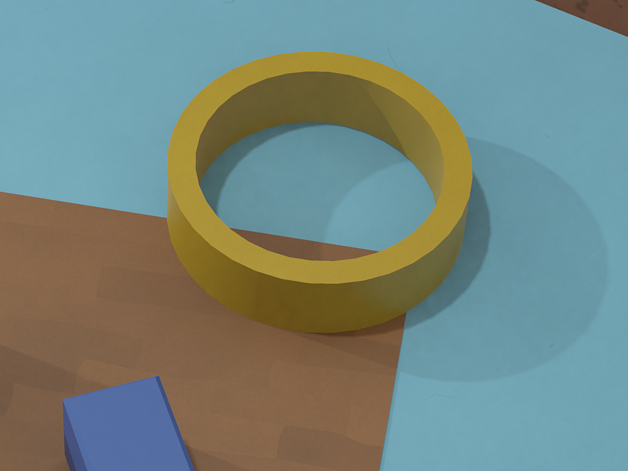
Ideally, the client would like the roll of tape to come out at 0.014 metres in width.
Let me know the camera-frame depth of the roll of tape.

0.816 metres

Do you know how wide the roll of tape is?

0.091 metres

